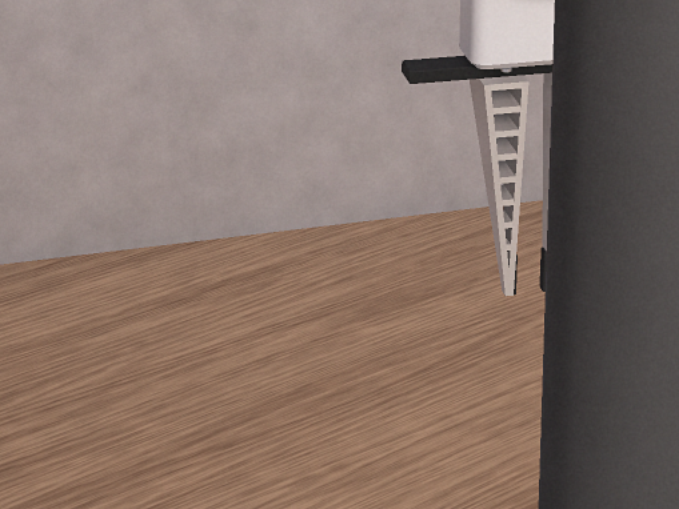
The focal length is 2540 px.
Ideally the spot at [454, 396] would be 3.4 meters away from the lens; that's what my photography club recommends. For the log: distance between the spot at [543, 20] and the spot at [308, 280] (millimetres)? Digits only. 2514
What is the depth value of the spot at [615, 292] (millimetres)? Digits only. 565
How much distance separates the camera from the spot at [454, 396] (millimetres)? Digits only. 3185
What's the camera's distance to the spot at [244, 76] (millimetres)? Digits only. 3687
